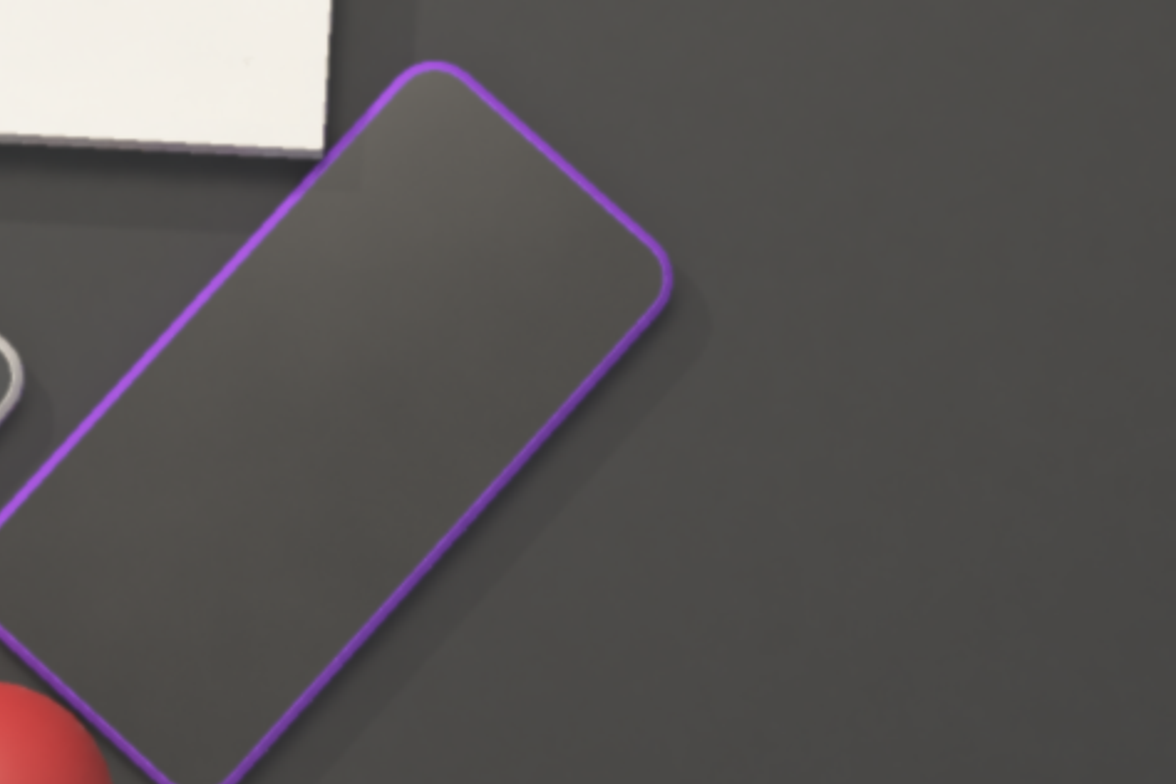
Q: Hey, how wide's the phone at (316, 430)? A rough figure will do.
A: approximately 8 cm
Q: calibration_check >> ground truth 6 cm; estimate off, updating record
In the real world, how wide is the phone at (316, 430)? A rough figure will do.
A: 6 cm
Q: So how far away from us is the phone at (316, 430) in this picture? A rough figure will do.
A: approximately 62 cm
